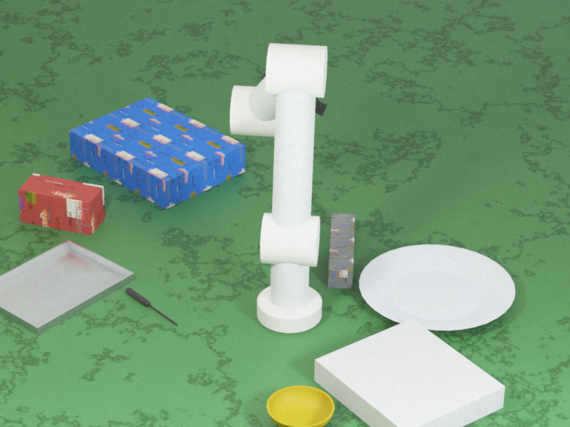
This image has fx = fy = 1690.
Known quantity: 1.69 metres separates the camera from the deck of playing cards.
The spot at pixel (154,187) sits 3.09 metres from the camera.
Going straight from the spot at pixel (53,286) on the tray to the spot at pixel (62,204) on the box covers 0.19 metres.
